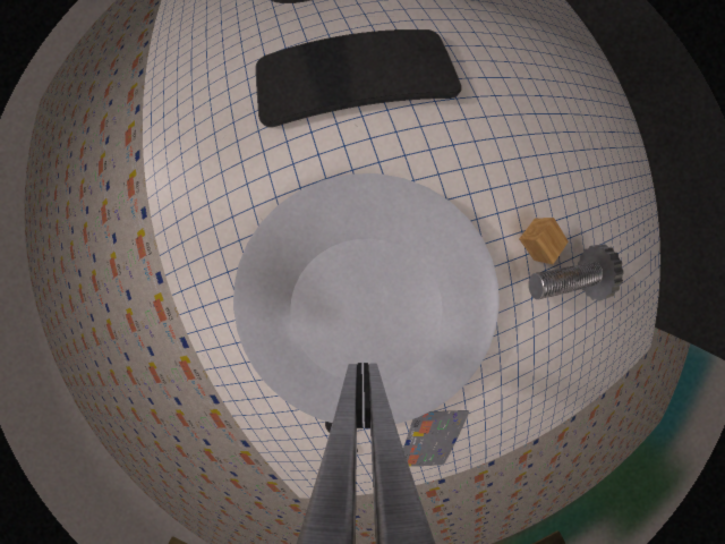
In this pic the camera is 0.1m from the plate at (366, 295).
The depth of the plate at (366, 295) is 0.1m.
